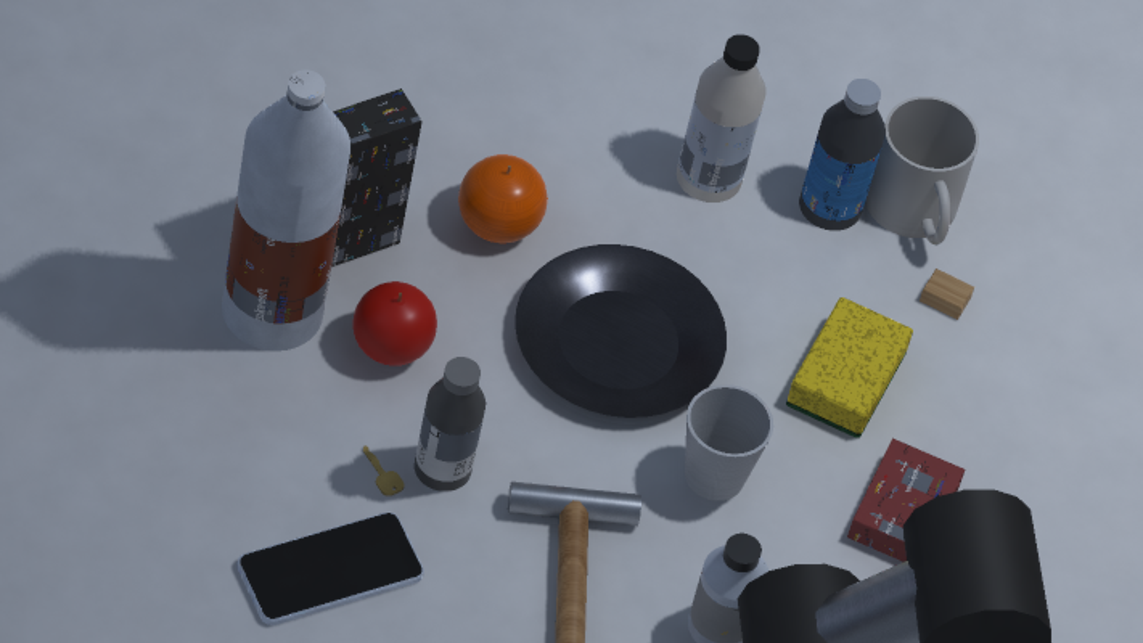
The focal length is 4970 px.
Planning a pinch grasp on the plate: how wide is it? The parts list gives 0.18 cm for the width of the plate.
Roughly 0.18 meters. The 0.18 cm figure must have the wrong number or unit.
